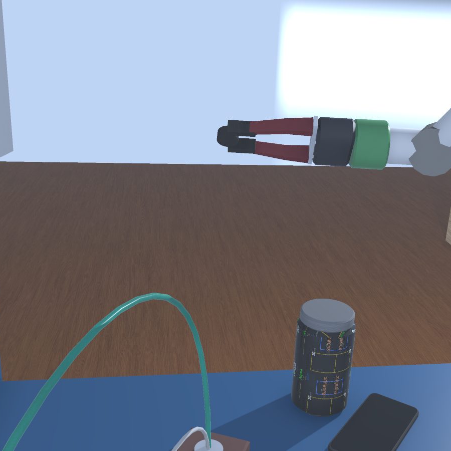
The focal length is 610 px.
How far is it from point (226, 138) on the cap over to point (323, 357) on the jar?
about 325 mm
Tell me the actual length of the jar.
about 148 mm
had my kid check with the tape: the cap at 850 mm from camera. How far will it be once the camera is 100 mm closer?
750 mm
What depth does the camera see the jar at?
about 750 mm
